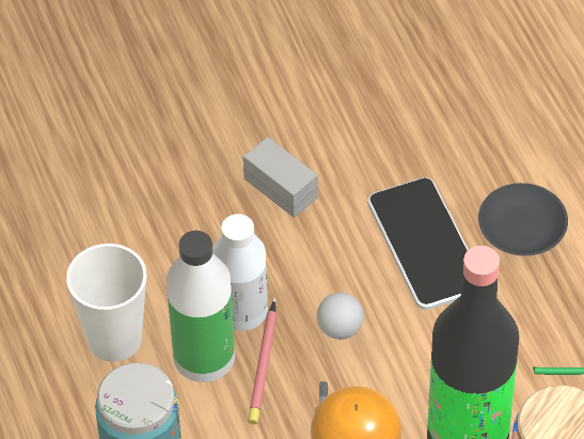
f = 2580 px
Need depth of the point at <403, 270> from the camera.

Approx. 2.52 meters

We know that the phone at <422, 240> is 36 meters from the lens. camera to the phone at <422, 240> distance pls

It looks closer to 2.53 meters, so I'd double-check that 36 meters.

